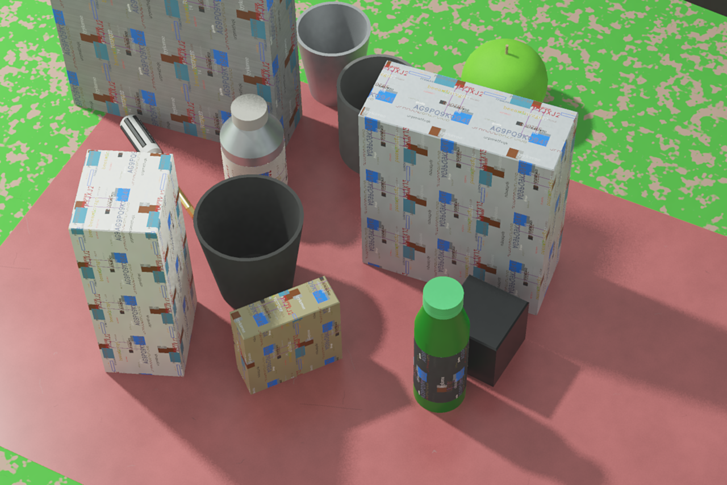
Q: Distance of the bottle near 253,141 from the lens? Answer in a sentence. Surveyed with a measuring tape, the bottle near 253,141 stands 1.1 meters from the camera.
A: You said it's 1.1 meters.
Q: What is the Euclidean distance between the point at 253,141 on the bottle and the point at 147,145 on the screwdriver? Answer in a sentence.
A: I get 0.1 meters.
